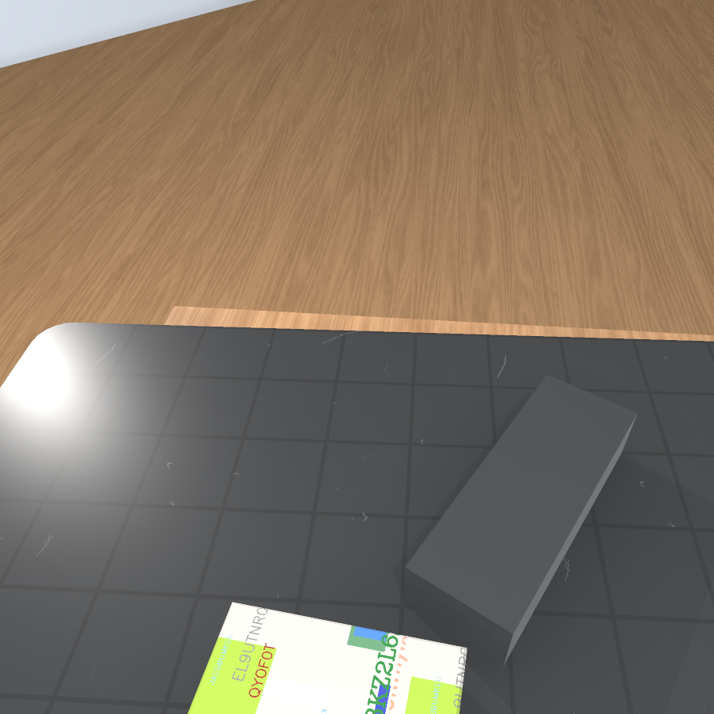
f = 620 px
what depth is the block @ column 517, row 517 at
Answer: ~207 mm
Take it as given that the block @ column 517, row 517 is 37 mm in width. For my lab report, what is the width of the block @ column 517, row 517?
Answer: 37 mm
